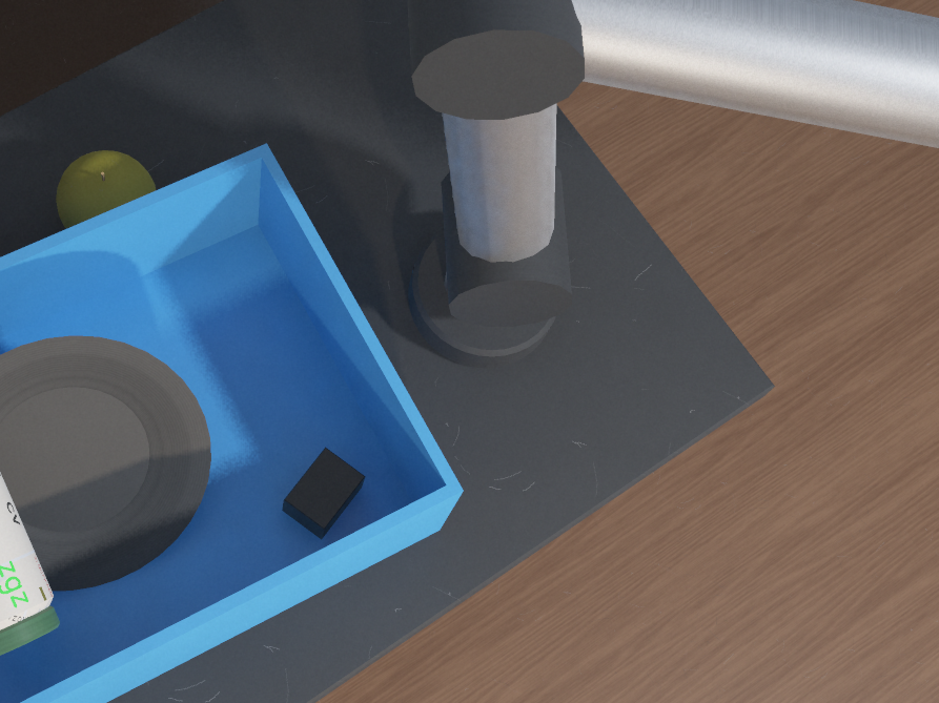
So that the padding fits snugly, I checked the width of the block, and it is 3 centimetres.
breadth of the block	3 centimetres
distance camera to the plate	79 centimetres
